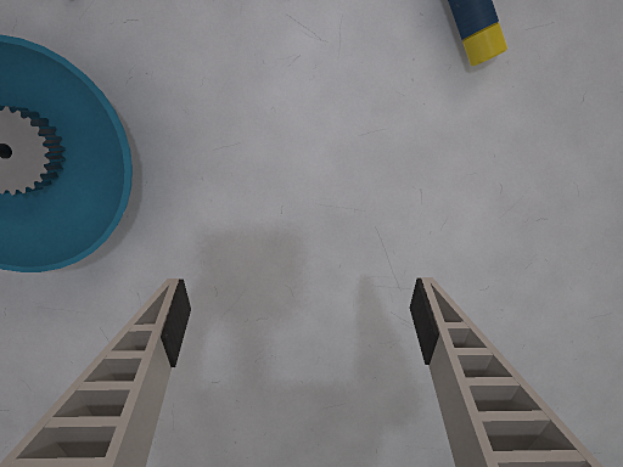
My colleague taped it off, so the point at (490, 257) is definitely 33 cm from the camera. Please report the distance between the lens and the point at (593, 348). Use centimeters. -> Approximately 35 cm.
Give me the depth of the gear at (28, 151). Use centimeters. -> Approximately 27 cm.
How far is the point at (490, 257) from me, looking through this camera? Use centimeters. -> 33 cm.
